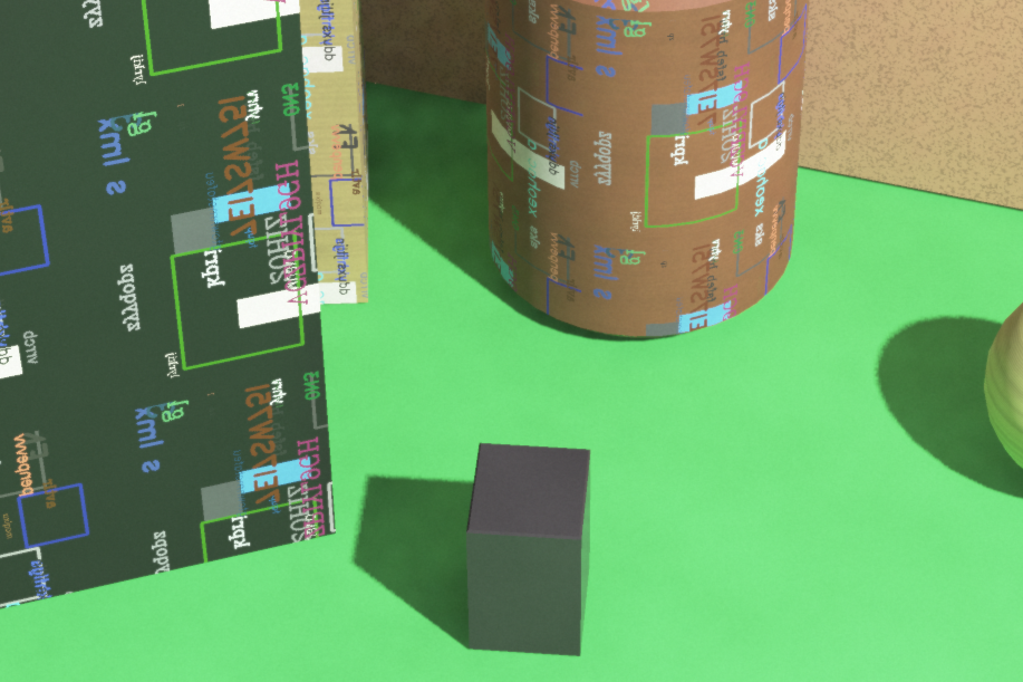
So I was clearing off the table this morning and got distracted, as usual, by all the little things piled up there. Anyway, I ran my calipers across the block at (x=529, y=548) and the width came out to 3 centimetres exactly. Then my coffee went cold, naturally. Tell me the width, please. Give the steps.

True size = 3.0 cm, as given
There's nothing to calculate: the width is 3.0 cm.
